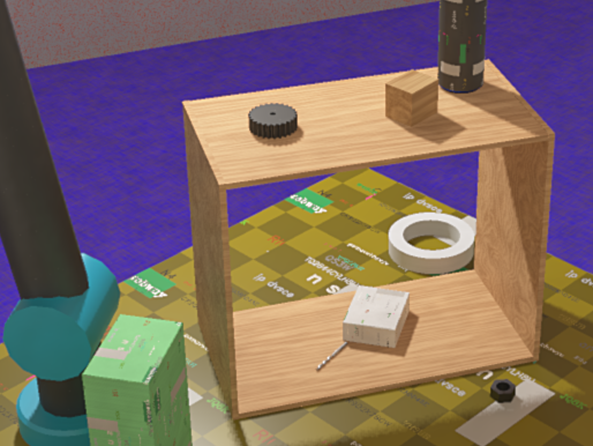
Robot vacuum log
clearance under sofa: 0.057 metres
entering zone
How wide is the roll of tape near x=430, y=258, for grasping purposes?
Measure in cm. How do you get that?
Distance ≈ 188.7 cm
Opposite edges: (389, 243), (473, 243)
Size in the image = 473 - 389 = 84 px
Focal length ≈ 1450 px
Real size = distance · size in the image / focal length = 188.7 · 84 / 1450 = 10.9 cm
